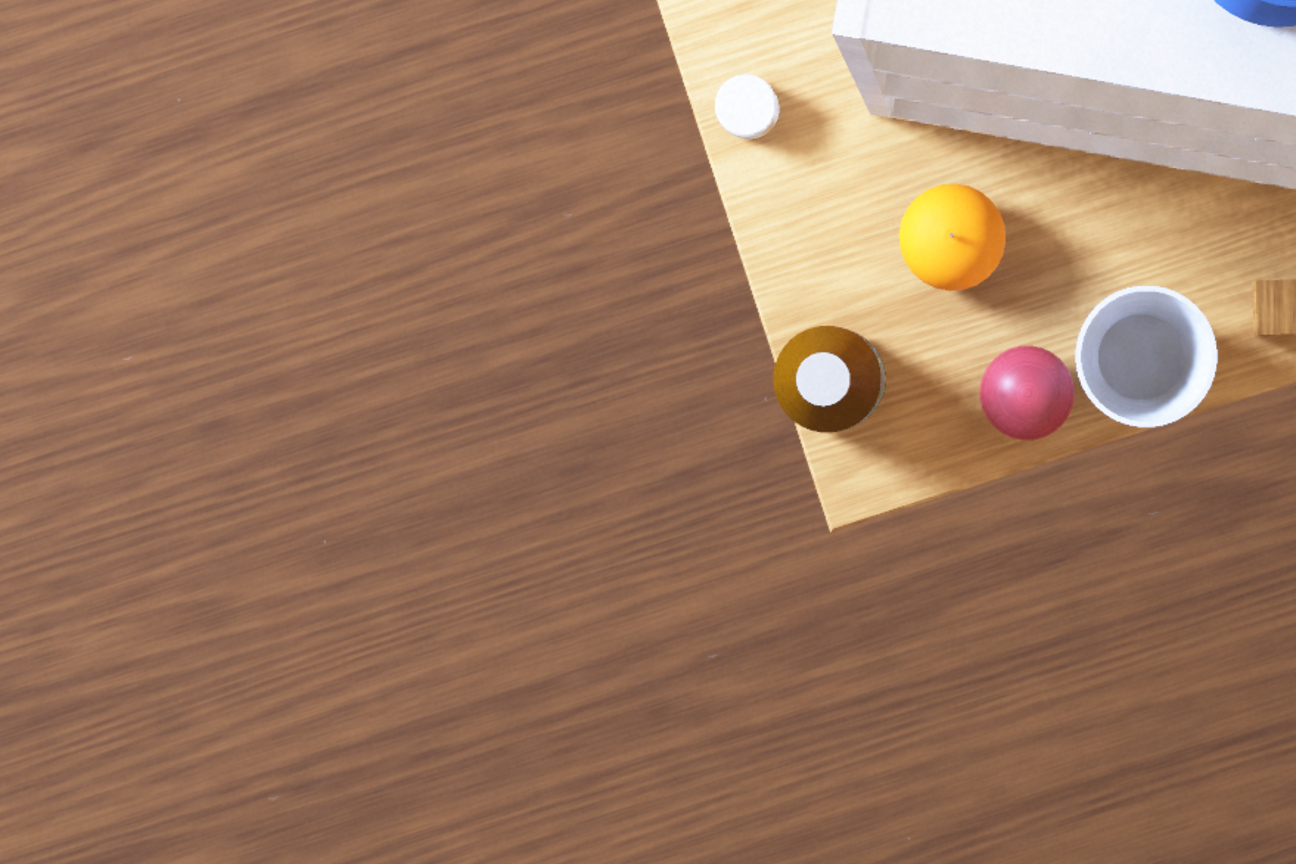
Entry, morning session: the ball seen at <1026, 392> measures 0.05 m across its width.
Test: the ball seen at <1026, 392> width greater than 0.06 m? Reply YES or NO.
NO.
